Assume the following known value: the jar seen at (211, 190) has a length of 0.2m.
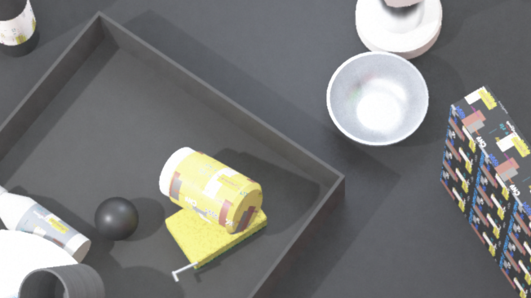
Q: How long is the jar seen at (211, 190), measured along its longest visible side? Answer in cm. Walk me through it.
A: Physical span = 20.0 cm (your figure)
So the length is 20.0 cm.
